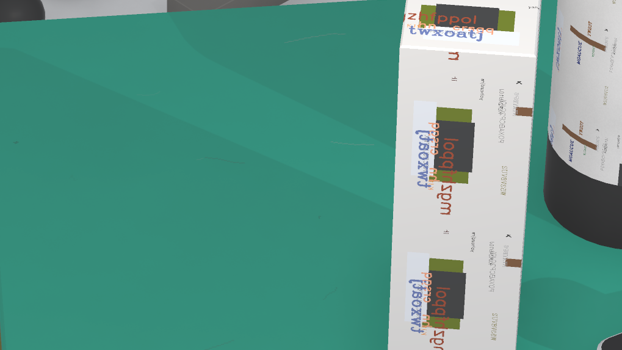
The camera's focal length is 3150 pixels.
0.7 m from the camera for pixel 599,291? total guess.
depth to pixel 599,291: 1.6 m
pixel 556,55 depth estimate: 1.5 m
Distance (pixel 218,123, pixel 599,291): 0.2 m
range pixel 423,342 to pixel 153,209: 0.3 m
